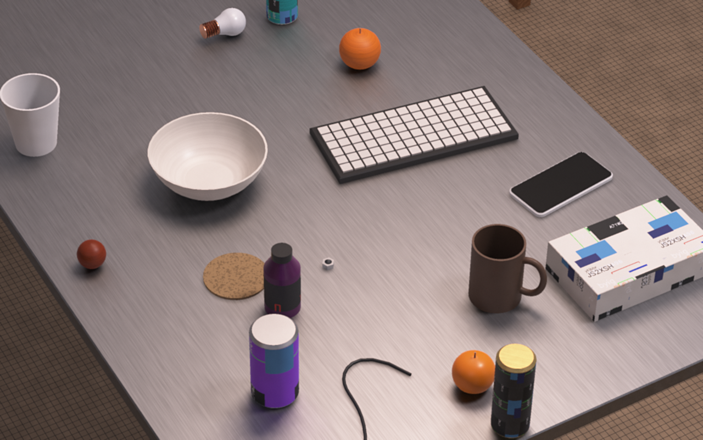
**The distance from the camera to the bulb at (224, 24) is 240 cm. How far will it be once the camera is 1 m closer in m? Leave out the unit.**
1.4

